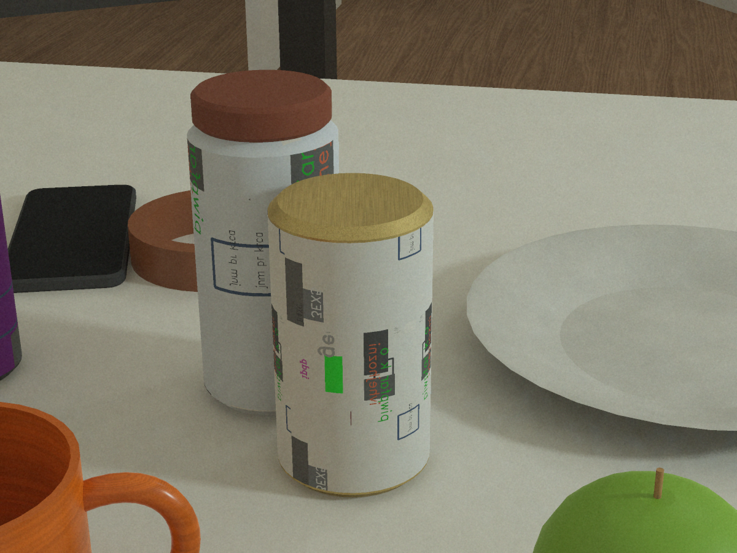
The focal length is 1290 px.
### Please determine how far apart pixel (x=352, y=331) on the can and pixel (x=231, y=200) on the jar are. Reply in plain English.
I get 8.9 cm.

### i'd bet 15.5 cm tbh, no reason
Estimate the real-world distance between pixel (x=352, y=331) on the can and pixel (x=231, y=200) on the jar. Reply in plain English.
They're about 8.9 cm apart.

